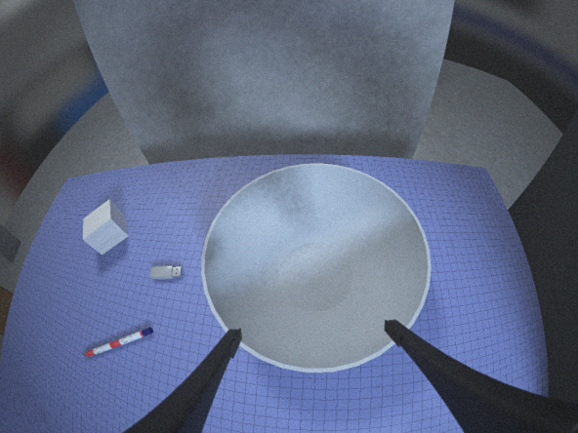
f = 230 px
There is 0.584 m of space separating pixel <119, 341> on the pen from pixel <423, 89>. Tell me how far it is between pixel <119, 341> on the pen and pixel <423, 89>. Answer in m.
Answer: 0.584 m
